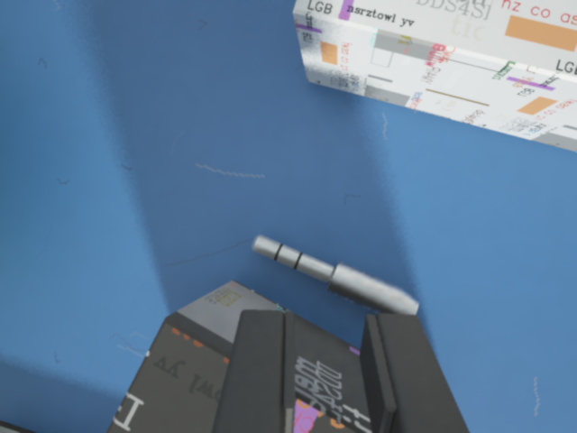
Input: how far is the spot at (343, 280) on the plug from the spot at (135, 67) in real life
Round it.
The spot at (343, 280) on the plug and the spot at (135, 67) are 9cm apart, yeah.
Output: 9cm
